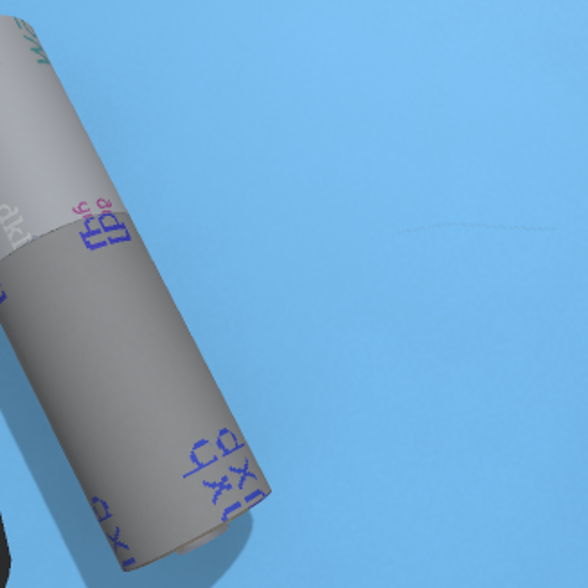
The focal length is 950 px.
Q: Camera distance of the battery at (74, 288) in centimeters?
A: It's 11.3 cm away.
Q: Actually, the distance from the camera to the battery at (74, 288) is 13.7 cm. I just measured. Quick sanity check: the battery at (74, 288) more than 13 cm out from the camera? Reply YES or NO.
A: YES
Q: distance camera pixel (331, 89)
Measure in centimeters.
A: 16.8 cm.
